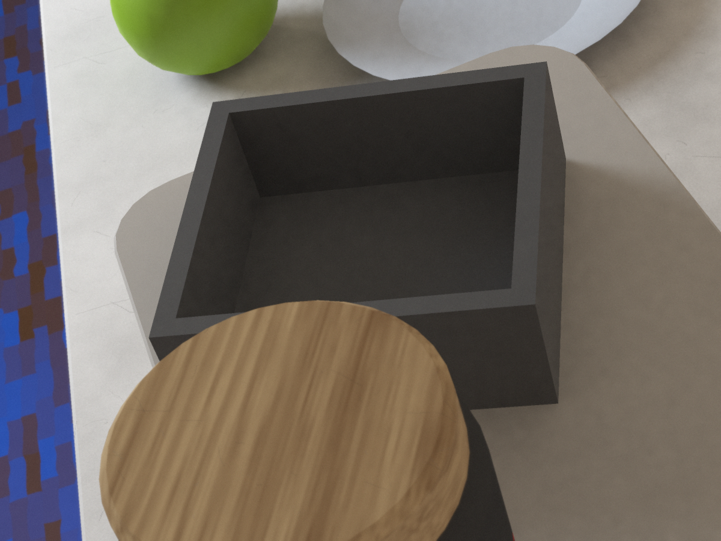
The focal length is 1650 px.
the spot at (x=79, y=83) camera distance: 85.9 centimeters
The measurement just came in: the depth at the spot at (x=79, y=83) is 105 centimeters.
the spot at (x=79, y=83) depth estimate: 105 centimeters
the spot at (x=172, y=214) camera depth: 62.3 centimeters
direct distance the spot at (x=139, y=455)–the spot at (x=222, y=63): 66.6 centimeters
